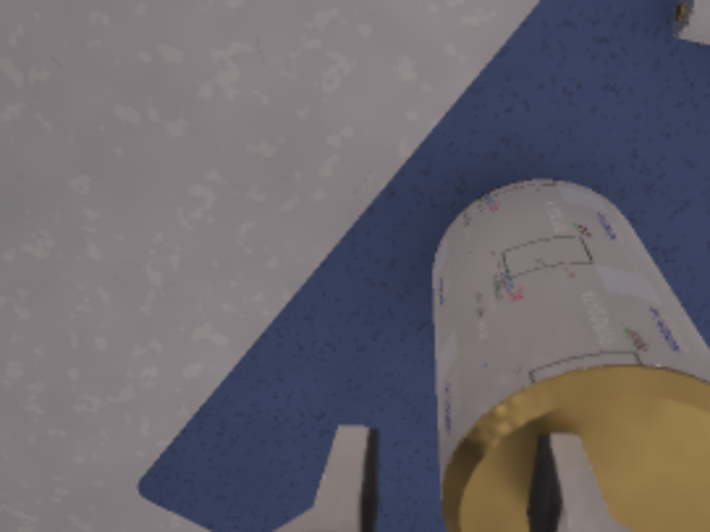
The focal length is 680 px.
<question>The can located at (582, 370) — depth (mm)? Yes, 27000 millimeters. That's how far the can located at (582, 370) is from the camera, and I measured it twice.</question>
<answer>About 134 millimeters, going by the photo. Is 27000 millimeters a typo?</answer>
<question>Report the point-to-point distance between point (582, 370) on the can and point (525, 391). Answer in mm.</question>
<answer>12 millimeters.</answer>
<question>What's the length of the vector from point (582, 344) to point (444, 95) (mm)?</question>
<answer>105 millimeters.</answer>
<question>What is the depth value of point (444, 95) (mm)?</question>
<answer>216 millimeters.</answer>
